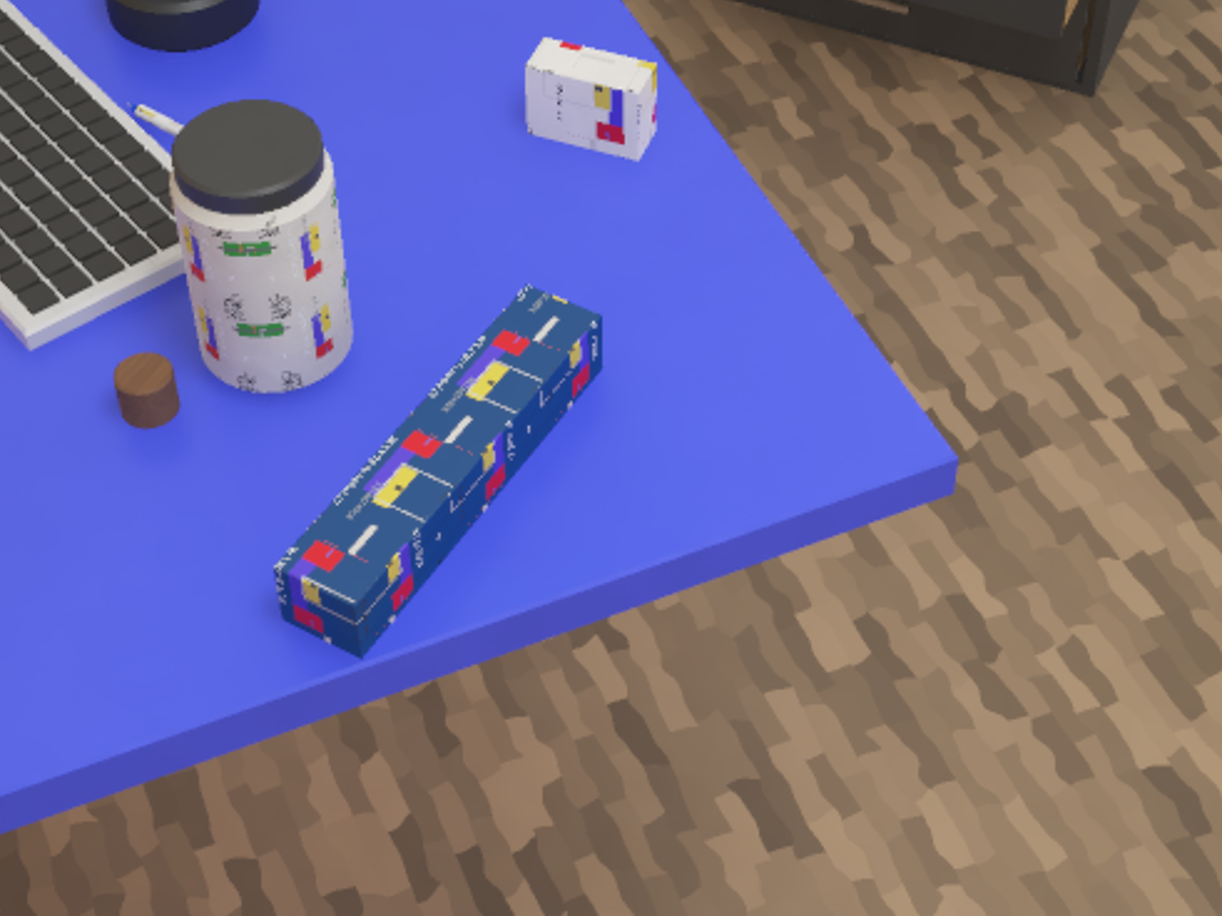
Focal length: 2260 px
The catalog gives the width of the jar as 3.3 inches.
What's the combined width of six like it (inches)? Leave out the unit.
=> 19.8
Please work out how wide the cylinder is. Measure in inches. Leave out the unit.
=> 1.3
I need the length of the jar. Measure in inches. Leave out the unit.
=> 6.6
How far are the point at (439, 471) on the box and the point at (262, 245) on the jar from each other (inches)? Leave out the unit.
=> 6
